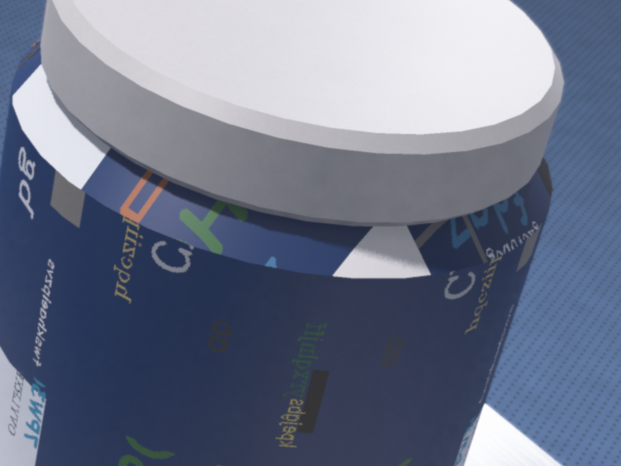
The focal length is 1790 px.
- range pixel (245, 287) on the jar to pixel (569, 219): 3.031 m.
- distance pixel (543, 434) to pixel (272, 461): 2.429 m.
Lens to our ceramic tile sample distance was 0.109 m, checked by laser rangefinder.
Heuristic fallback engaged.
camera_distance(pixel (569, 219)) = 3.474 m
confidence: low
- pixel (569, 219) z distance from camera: 3.243 m.
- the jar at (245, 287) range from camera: 0.249 m.
